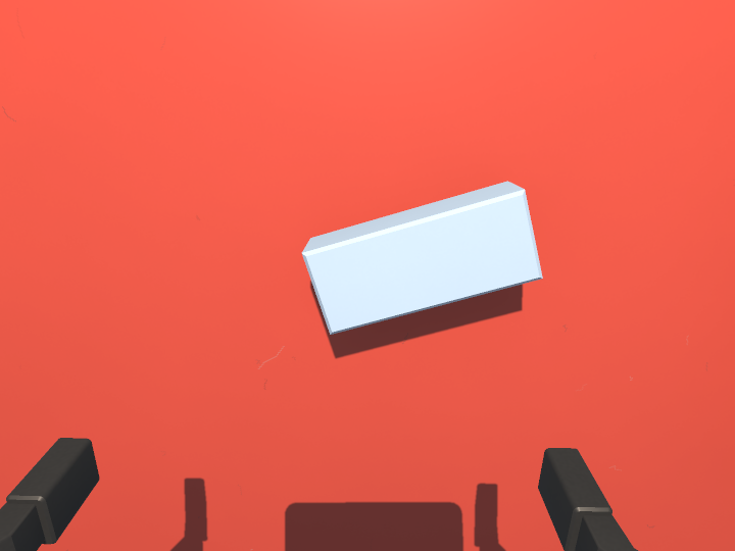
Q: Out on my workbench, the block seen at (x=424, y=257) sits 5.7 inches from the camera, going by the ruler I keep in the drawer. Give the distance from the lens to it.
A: 5.7 inches.
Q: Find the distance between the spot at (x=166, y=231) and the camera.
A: 6.6 inches.
